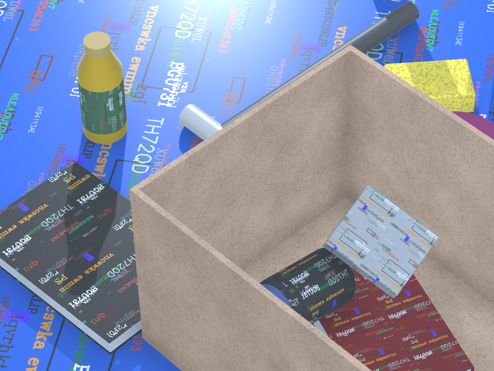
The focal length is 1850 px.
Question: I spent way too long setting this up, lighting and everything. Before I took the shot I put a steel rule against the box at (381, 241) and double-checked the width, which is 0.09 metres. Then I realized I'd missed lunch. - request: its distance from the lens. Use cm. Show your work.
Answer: Actual size = 9.0 cm (as stated)
Edges: (345, 215), (416, 267)
Apparent size = √((416 − 345)² + (267 − 215)²) = 88 px
Depth = focal length × actual size / apparent size = 1850 × 9.0 / 88 = 189.2 cm
